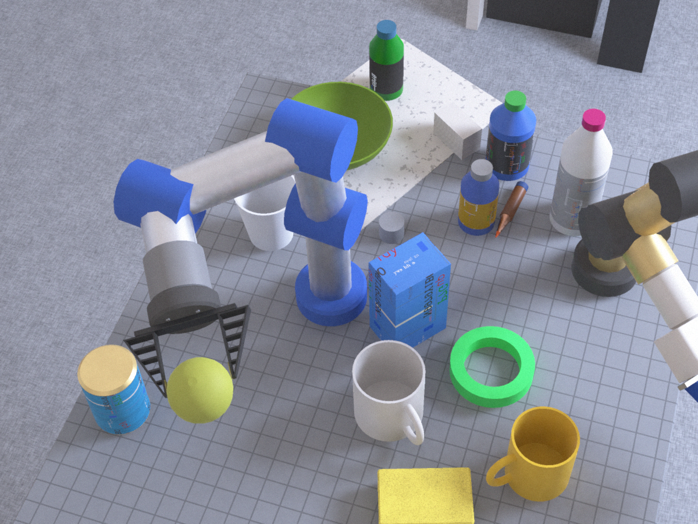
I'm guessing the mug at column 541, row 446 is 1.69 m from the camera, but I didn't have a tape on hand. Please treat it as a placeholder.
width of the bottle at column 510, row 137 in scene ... 0.07 m
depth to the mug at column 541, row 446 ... 1.46 m
